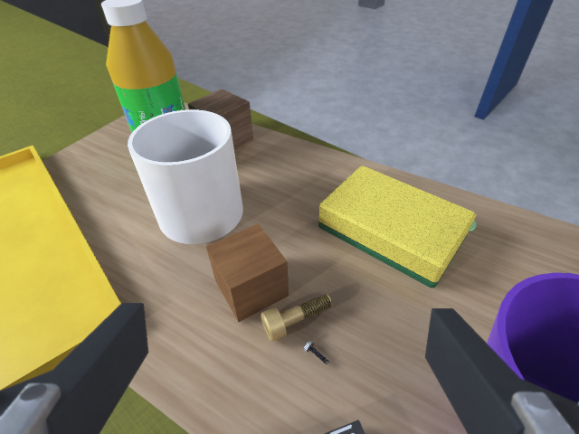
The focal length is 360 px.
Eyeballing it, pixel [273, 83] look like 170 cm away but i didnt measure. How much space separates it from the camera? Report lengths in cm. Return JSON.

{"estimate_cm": 206.1}

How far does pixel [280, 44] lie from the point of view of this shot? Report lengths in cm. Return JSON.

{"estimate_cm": 249}

